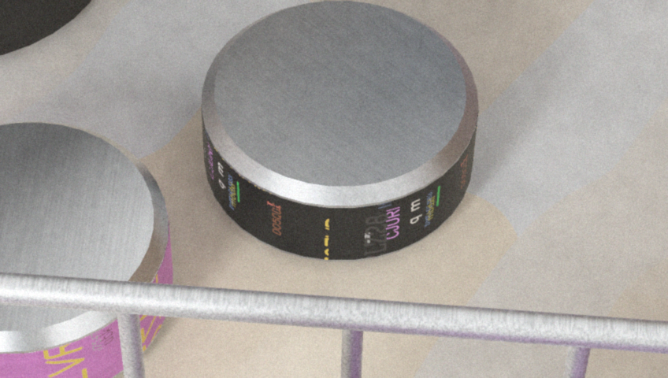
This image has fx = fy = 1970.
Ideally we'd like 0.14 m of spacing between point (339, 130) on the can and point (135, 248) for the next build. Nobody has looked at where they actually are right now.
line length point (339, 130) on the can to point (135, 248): 0.074 m.
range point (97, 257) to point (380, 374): 0.09 m.
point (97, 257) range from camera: 0.557 m.
